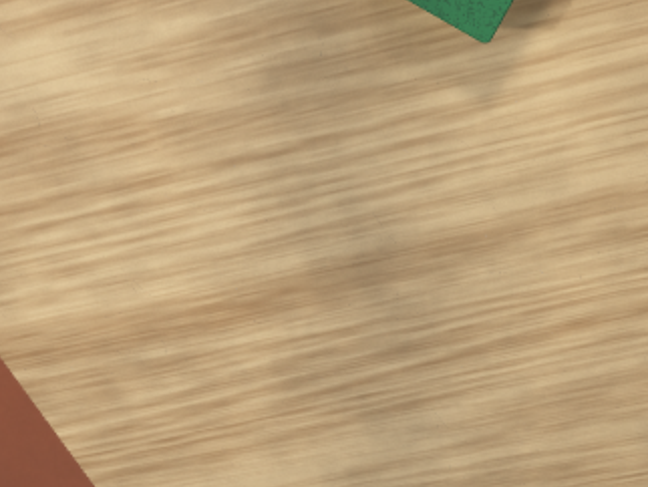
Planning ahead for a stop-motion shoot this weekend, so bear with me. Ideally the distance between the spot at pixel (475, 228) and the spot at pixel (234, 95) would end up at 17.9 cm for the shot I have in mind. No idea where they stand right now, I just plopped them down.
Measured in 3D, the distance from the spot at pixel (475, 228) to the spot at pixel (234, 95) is 14.9 cm.
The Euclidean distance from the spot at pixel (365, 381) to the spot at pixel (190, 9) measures 24.5 cm.
